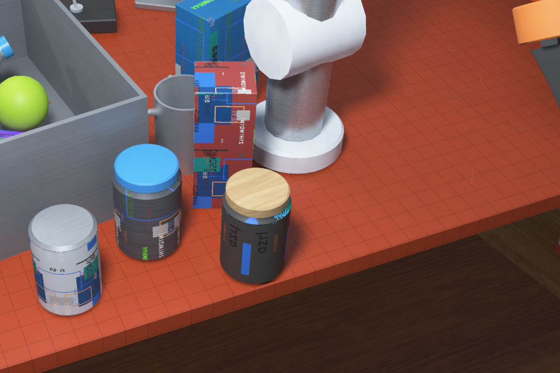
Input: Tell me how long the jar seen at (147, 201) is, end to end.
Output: roughly 0.138 meters
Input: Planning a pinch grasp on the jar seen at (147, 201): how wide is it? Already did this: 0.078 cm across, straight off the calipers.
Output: 0.078 cm can't be right. It looks like about 0.078 meters.
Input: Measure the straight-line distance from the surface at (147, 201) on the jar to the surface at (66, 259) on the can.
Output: roughly 0.119 meters
